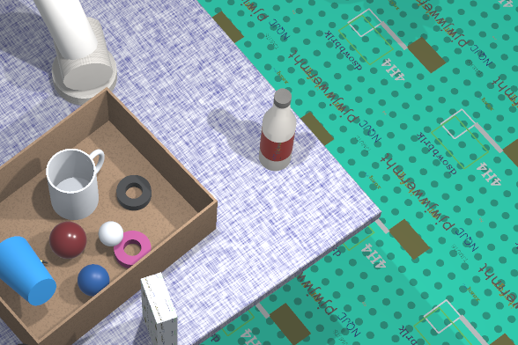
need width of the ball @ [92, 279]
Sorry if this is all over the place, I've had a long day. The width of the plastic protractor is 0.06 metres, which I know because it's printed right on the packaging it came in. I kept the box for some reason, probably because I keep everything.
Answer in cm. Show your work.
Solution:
Depth ≈ 268.7 cm
Edges: (80, 288), (104, 269)
Apparent size = √((104 − 80)² + (288 − 269)²) = 31 px
Focal length ≈ 1540 px
Actual size = depth × apparent size ÷ focal length = 268.7 × 31 ÷ 1540 = 5.4 cm
